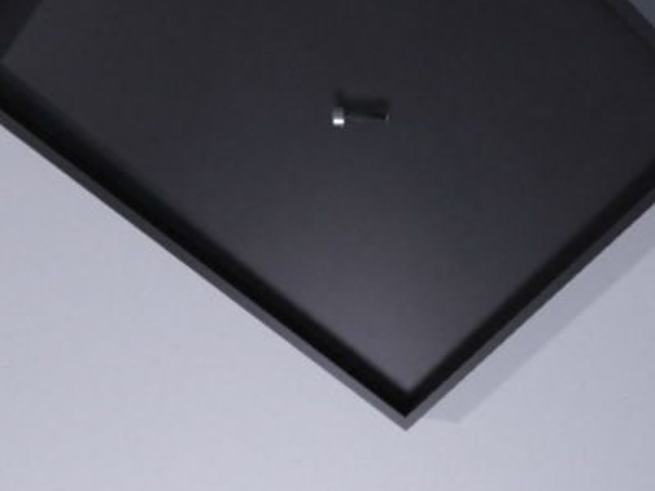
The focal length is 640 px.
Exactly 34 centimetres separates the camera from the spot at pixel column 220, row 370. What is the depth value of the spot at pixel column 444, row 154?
28 centimetres.

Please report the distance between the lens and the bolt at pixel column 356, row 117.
28 centimetres from the camera.

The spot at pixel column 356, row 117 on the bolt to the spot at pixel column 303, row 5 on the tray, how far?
I get 5 centimetres.

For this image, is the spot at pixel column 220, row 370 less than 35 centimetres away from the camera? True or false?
true

